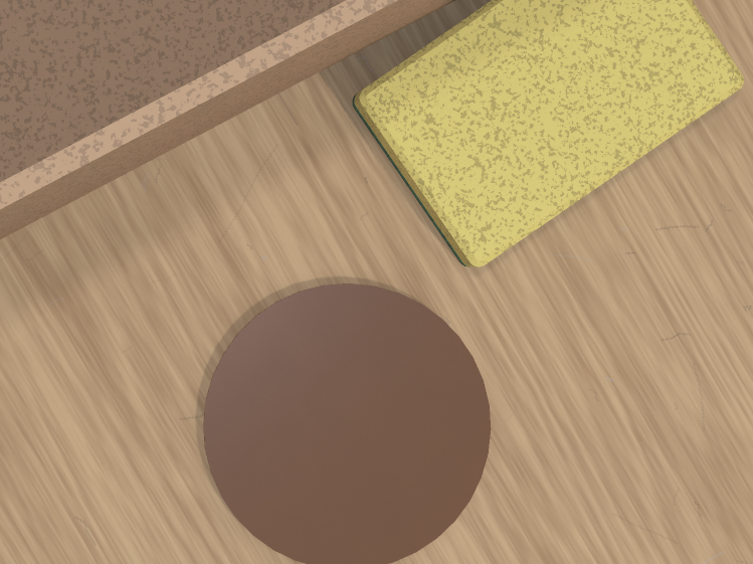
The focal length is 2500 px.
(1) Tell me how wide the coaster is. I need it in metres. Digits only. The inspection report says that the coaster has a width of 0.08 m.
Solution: 0.08
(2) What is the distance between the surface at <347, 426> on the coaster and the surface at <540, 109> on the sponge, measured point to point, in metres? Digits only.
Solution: 0.103
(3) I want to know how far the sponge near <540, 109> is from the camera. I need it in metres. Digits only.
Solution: 0.679
